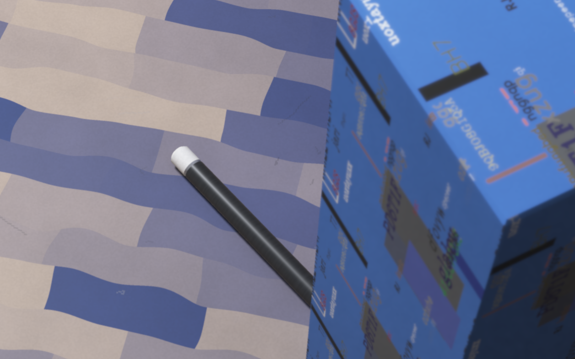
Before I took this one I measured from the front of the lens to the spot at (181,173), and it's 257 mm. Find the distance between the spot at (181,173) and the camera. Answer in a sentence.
The spot at (181,173) has a depth from the camera of 257 mm.
